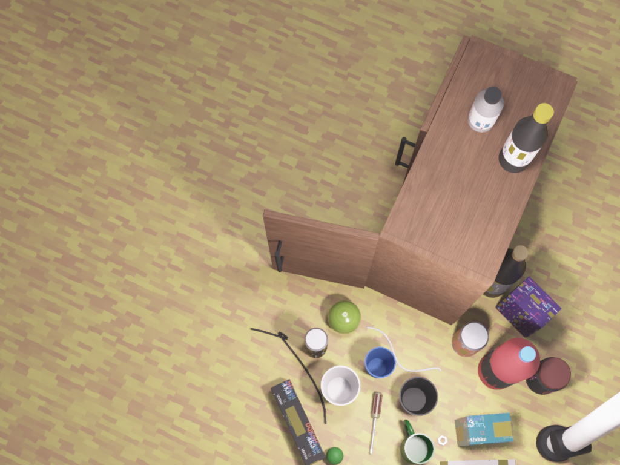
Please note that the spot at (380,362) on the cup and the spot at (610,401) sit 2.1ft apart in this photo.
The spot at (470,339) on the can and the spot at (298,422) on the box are 1.4ft apart.
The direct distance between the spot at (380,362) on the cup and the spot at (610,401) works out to 2.1ft.
